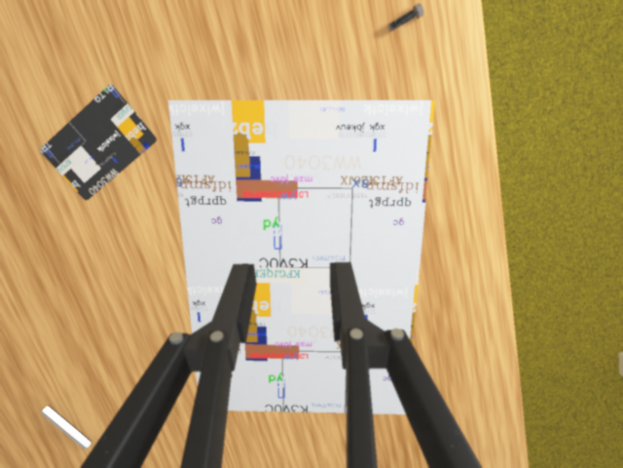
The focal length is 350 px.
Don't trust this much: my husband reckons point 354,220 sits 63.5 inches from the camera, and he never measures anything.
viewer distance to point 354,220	11.8 inches
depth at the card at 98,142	11.3 inches
